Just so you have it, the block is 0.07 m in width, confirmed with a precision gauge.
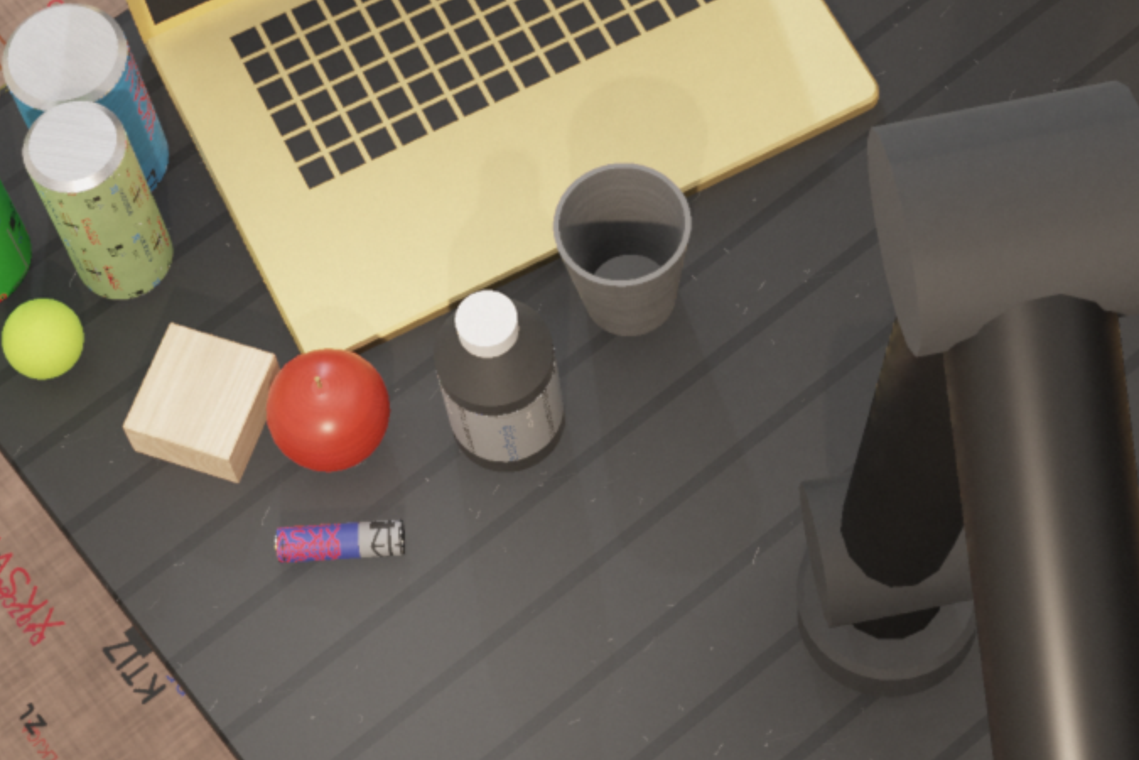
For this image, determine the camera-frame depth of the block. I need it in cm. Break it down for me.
Real size ~ 7.0 cm (as stated)
Edges: (144, 383), (264, 421)
Size in the image = sqrt((264 - 144)**2 + (421 - 383)**2) = 126 px
Focal length ~ 2890 px
Distance = focal length * real size / size in the image = 2890 * 7.0 / 126 = 160.6 cm
